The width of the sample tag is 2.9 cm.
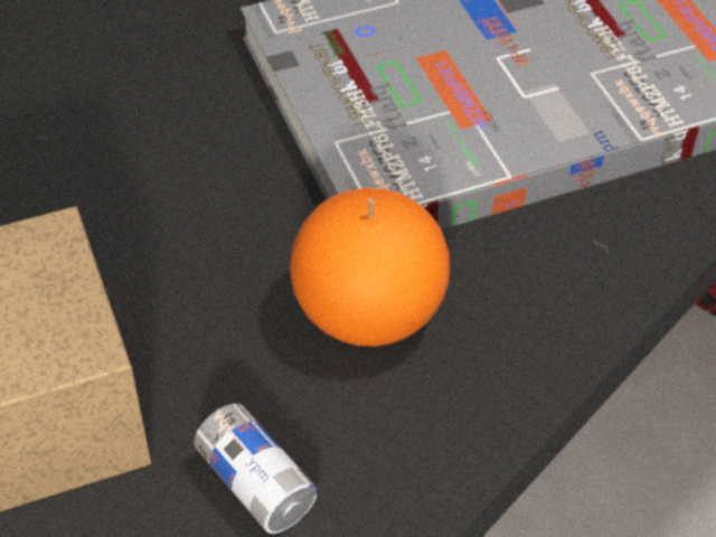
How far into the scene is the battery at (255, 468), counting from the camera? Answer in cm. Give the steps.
Physical size ≈ 2.5 cm
Edge pixels: (231, 488), (278, 446)
Size in the image = sqrt((278 - 231)^2 + (488 - 446)^2) = 63 px
Focal length ≈ 1350 px
Distance from the camera = focal length * physical size / size in the image = 1350 * 2.5 / 63 = 53.6 cm
